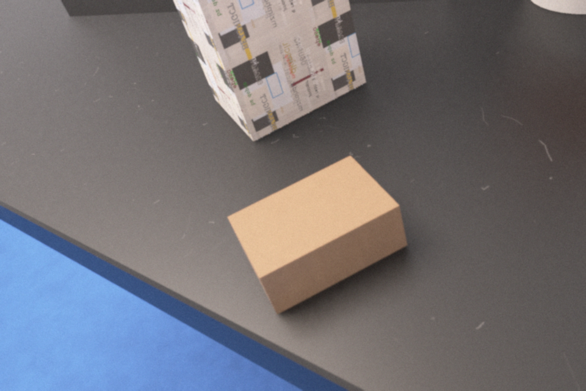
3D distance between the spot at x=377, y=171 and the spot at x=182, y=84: 20 cm
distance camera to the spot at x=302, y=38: 30 cm
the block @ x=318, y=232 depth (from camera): 22 cm
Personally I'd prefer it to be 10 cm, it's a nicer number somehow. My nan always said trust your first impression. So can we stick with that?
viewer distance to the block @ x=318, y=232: 22 cm
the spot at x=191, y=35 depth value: 33 cm
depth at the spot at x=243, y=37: 29 cm
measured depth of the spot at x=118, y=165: 34 cm
